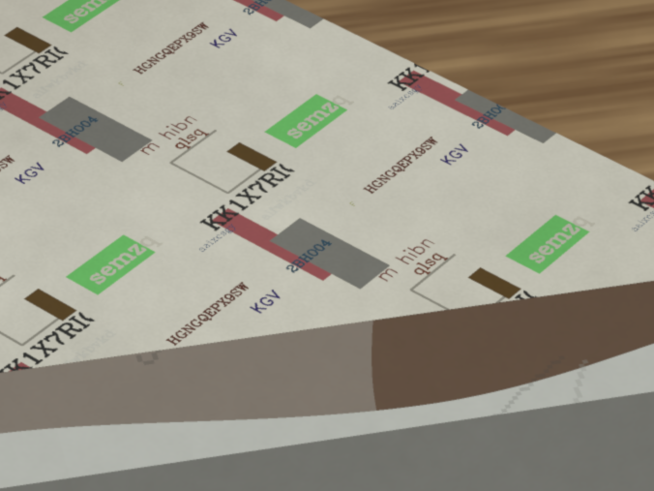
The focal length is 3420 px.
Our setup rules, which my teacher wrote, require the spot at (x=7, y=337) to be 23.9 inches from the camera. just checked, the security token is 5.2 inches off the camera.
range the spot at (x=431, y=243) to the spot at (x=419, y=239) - 0.1 inches
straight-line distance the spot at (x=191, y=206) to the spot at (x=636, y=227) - 3.8 inches
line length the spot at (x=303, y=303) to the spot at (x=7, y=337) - 2.5 inches
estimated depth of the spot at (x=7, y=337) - 27.8 inches
